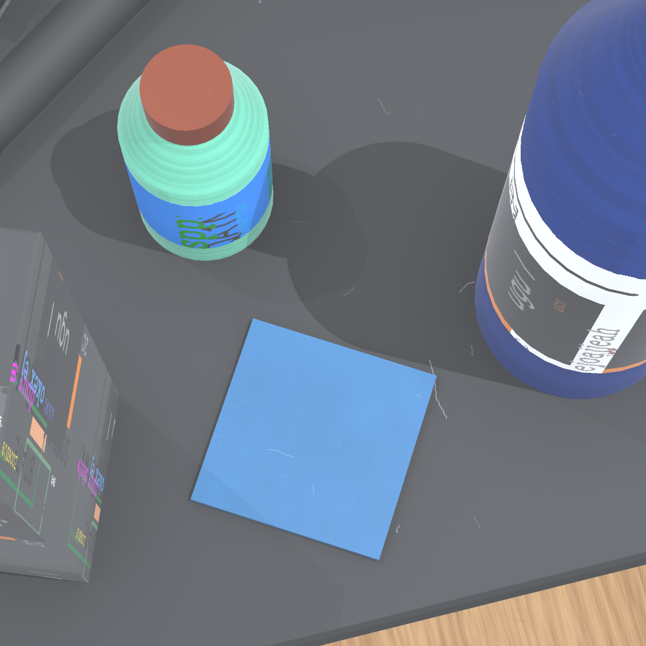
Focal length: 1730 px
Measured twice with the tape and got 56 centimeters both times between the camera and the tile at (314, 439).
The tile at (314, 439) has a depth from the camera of 56 centimeters.
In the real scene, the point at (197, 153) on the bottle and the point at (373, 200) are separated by 9.5 centimeters, point to point.
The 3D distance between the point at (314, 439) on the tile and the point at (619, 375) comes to 9.9 centimeters.
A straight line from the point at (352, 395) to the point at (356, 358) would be 1.2 centimeters long.
